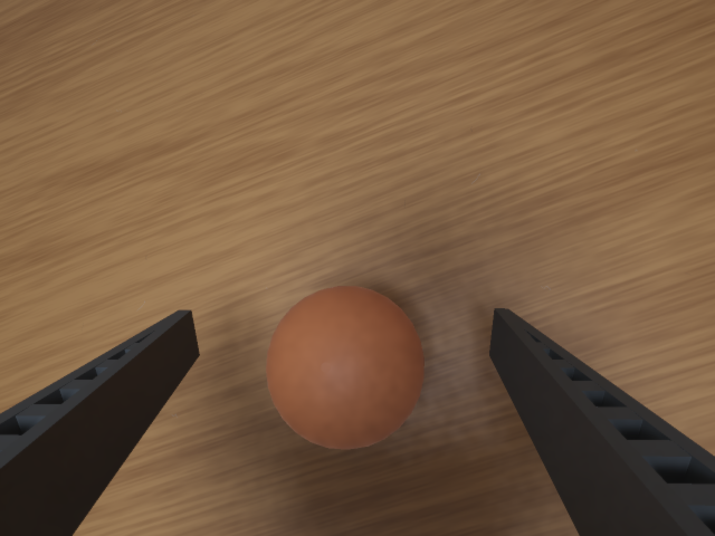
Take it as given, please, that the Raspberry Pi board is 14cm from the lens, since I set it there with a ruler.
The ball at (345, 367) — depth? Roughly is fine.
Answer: around 11cm
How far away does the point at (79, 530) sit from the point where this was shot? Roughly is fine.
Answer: around 17cm
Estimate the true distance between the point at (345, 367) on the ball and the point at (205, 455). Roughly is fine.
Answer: around 10cm
